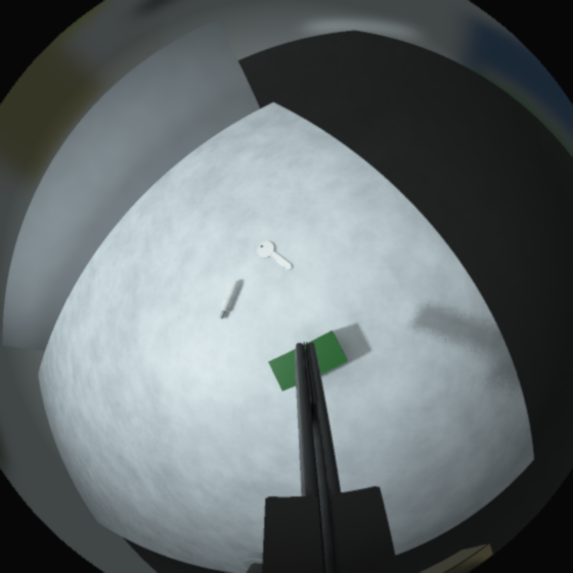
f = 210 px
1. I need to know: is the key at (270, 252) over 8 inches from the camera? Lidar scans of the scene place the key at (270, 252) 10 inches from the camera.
Yes.
